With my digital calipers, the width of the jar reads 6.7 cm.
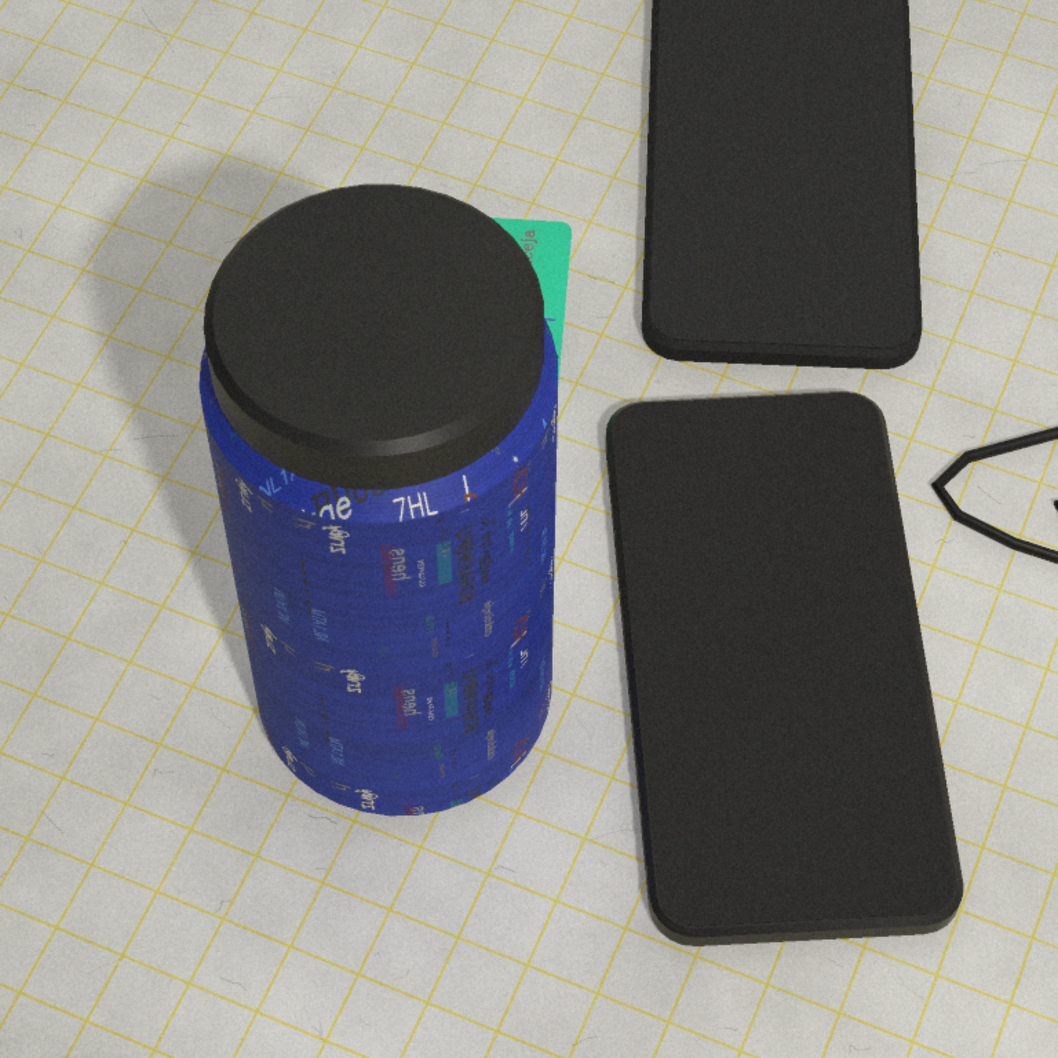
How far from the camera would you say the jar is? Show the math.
Real size = 6.7 cm (your figure)
Opposite edges: (219, 499), (554, 499)
Size in the image = 554 - 219 = 335 px
Focal length ≈ 2490 px
Distance = focal length · real size / size in the image = 2490 · 6.7 / 335 = 49.8 cm
